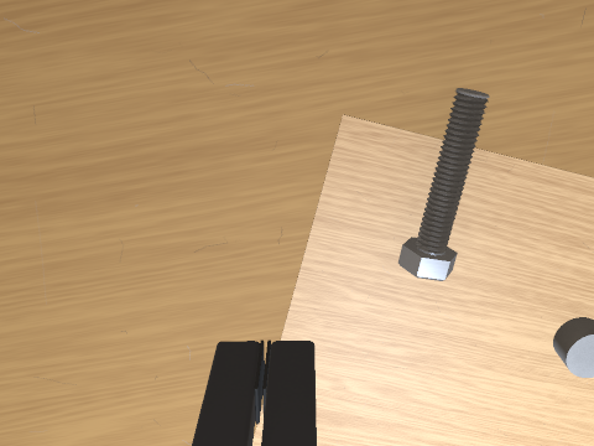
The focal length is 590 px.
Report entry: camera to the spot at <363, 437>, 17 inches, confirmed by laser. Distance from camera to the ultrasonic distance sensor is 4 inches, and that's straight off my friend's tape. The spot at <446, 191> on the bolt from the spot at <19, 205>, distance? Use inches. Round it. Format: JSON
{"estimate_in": 10}
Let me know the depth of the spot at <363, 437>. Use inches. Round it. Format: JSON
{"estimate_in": 17}
